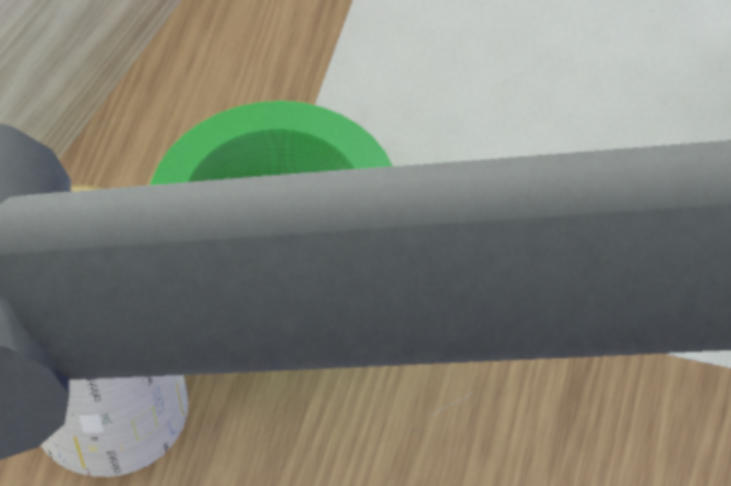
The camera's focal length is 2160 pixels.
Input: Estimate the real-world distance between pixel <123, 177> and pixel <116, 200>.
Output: about 18.7 inches
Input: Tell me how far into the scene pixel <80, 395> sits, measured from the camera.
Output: about 32.8 inches
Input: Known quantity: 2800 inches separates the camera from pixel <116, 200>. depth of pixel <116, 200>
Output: I think there's been a mix-up: it looks like 20.1 inches, not 2800 inches.
